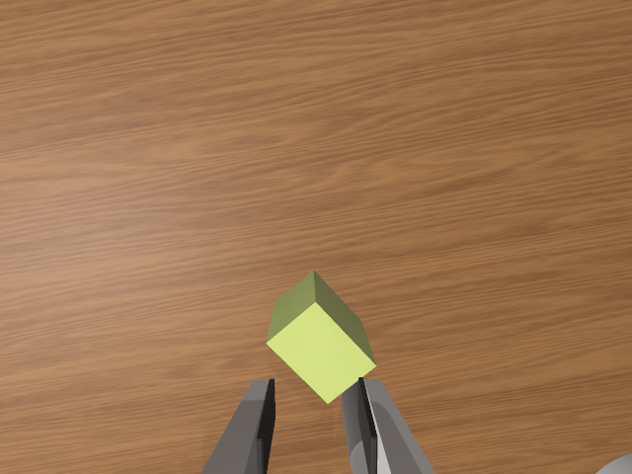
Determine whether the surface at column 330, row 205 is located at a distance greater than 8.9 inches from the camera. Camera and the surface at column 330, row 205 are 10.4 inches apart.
yes
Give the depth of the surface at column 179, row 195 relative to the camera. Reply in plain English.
10.2 inches from the camera.
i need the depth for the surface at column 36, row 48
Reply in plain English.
9.3 inches from the camera.
